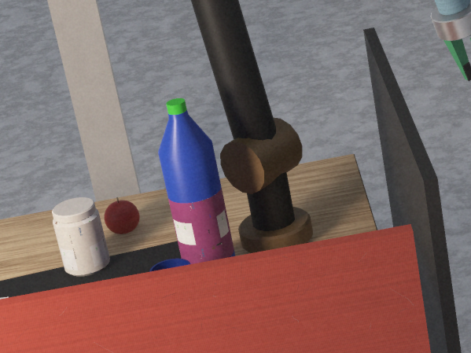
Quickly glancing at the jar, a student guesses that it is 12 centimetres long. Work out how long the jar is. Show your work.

Distance ≈ 260.4 cm
Endpoints: (71, 198), (90, 274)
Size in the image = √((90 − 71)² + (274 − 198)²) = 78 px
Focal length ≈ 1520 px
True size = distance × size in the image / focal length = 260.4 × 78 / 1520 = 13.4 cm
